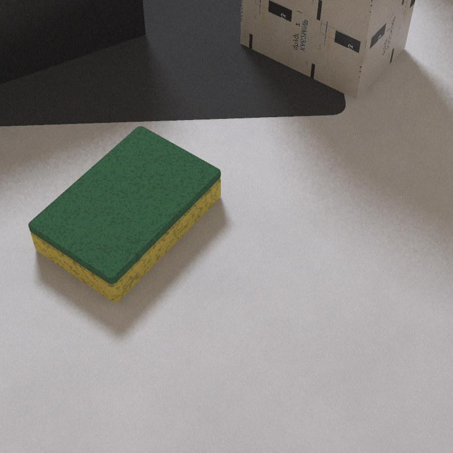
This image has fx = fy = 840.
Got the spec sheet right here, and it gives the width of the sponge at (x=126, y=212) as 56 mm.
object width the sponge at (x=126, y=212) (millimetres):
56
